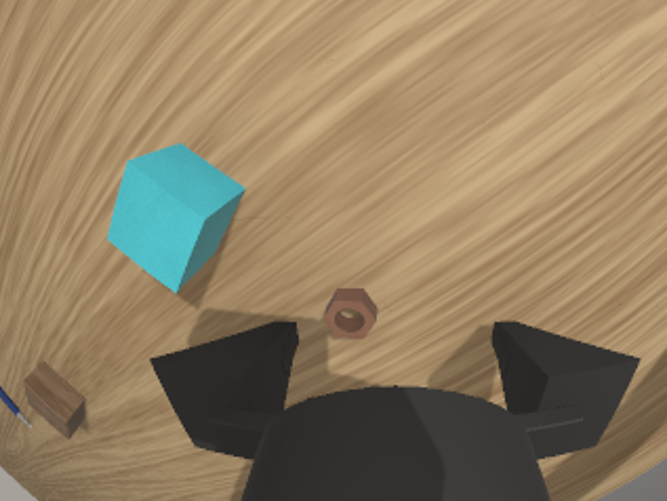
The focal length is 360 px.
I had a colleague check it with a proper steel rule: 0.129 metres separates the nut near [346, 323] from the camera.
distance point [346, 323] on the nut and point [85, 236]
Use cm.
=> 12.3 centimeters
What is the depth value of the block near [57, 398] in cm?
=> 19.2 centimeters
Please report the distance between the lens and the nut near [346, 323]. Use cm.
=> 12.9 centimeters
